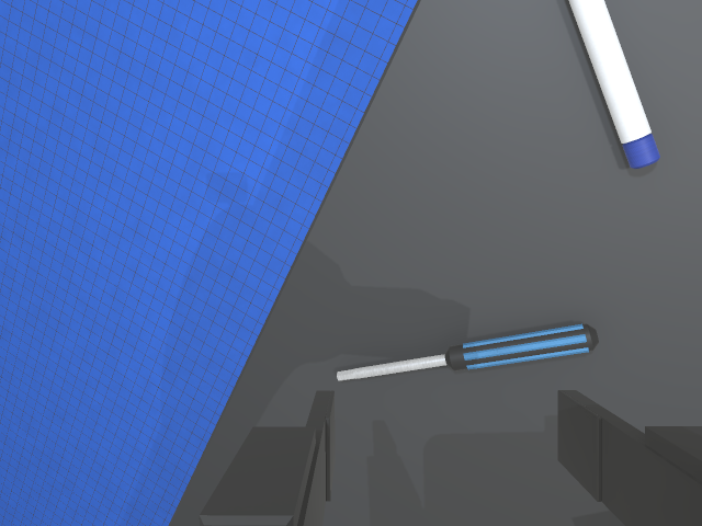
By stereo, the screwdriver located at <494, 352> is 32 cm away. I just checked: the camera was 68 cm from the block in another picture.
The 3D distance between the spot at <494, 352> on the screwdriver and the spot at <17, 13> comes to 221 cm.
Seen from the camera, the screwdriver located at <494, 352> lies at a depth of 32 cm.
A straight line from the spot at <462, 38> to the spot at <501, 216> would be 11 cm long.
